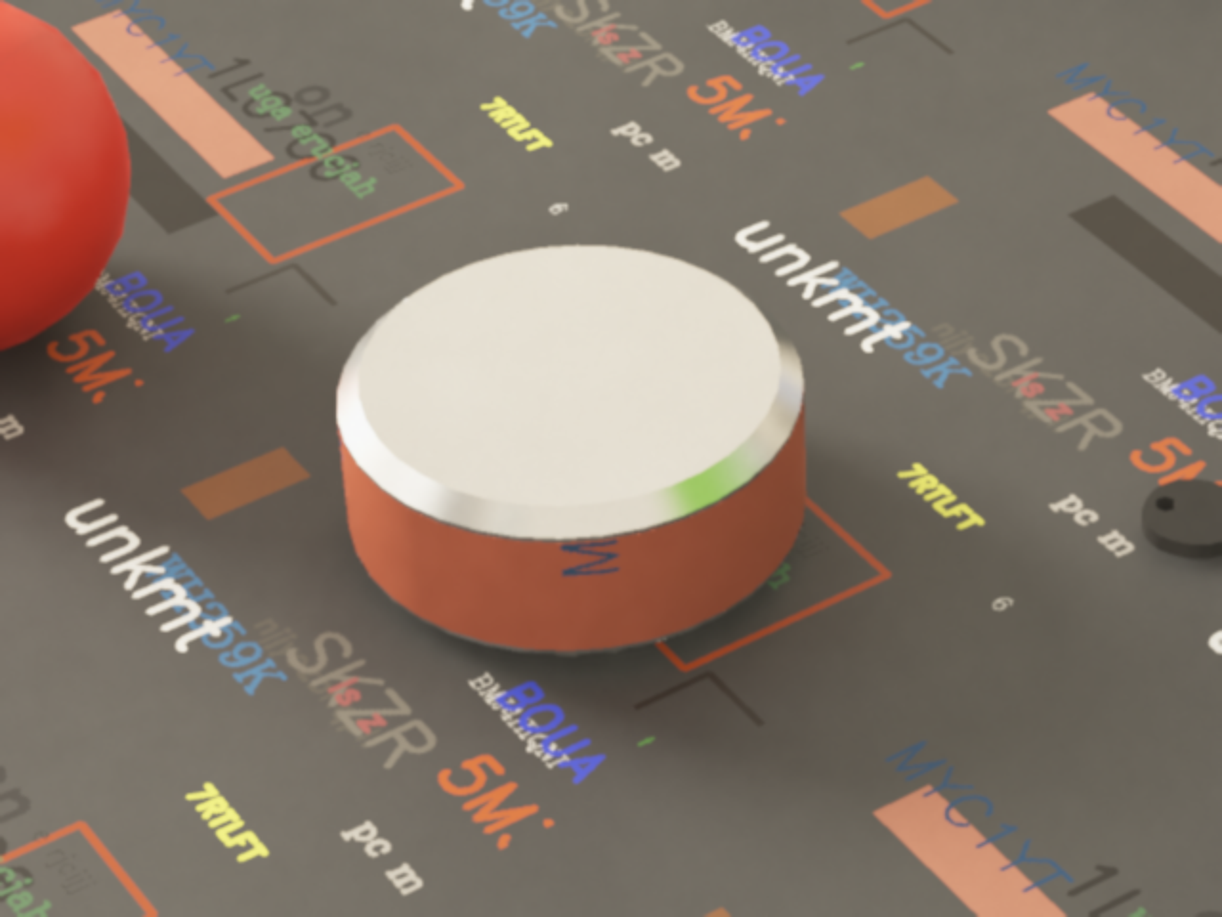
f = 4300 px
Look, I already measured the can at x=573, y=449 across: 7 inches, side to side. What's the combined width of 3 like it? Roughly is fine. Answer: 21 inches
